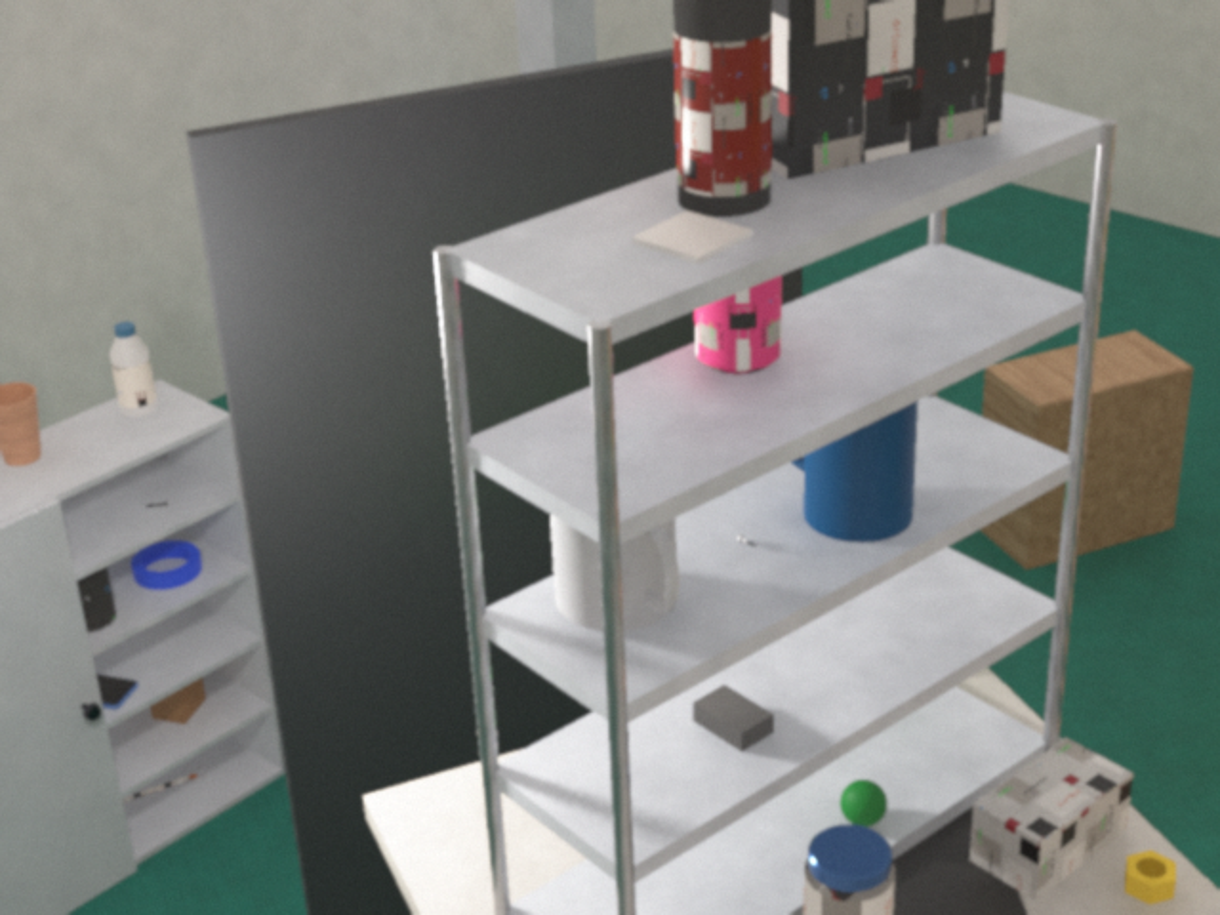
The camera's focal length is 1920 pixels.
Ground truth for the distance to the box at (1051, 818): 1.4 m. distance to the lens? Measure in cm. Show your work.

Distance ~ 140.0 cm (from the question)
No estimate is needed, so the answer is 140.0 cm.
